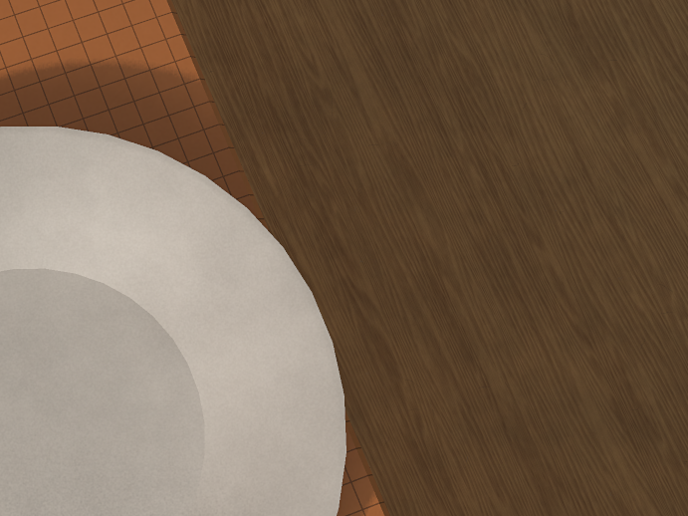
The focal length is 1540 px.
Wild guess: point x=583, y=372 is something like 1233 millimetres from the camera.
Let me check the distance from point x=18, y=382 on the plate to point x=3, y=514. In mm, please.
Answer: 42 millimetres
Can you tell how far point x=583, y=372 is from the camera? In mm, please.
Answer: 1164 millimetres
